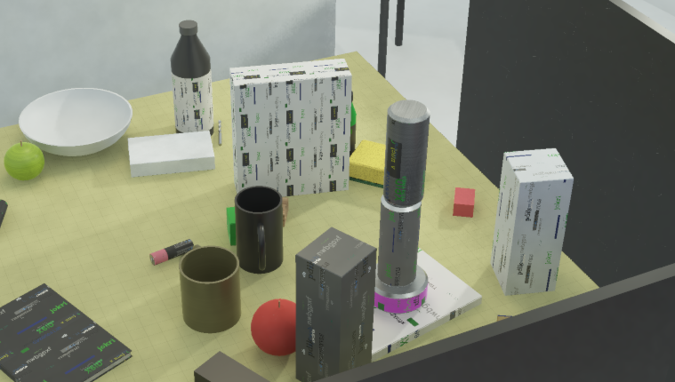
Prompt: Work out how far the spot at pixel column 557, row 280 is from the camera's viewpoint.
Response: 1.63m.

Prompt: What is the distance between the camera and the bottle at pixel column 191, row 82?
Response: 1.84m.

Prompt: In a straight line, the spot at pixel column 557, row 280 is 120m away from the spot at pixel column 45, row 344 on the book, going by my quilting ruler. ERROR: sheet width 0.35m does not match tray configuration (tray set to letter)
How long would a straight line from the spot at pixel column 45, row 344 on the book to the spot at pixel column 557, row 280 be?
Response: It looks closer to 0.72m, so I'd double-check that 120m.

